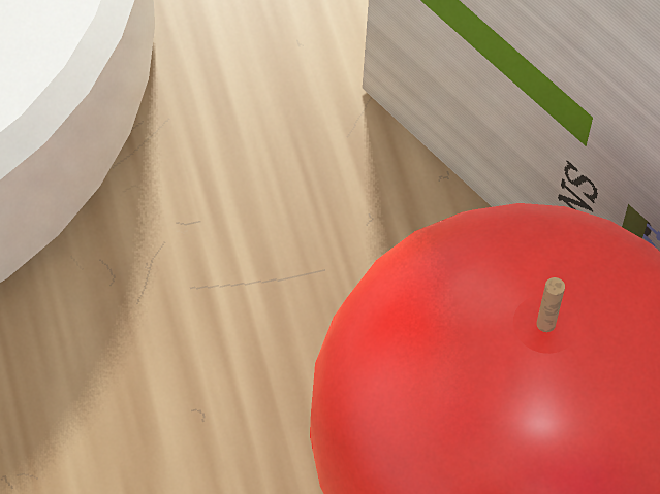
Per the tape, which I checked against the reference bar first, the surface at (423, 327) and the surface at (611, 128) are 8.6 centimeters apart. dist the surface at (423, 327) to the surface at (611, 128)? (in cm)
8.6
